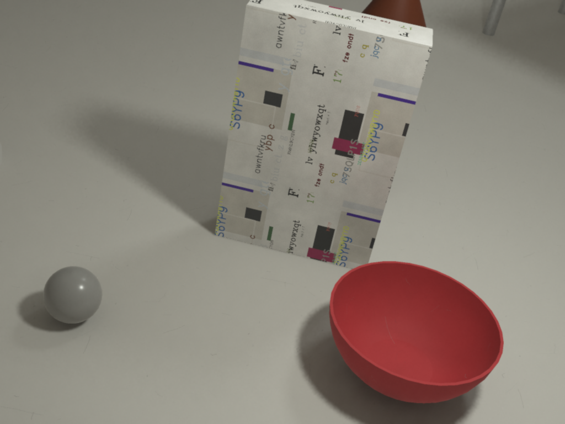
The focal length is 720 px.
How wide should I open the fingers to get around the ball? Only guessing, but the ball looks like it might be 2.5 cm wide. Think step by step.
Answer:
Depth ≈ 70.5 cm
Opposite edges: (43, 294), (101, 294)
Span in the image = 101 − 43 = 58 px
Physical span = depth × span in the image ÷ focal length = 70.5 × 58 ÷ 720 = 5.7 cm
